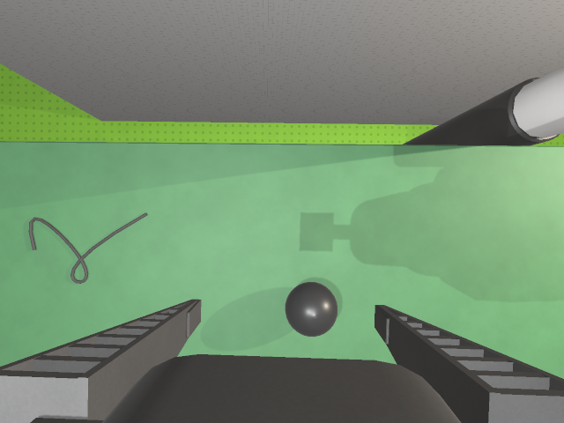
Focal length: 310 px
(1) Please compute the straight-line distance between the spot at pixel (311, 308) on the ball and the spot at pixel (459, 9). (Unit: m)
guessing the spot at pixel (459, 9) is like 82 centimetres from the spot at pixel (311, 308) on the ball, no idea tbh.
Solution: 0.627 m
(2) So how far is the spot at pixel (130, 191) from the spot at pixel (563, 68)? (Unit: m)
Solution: 0.554 m
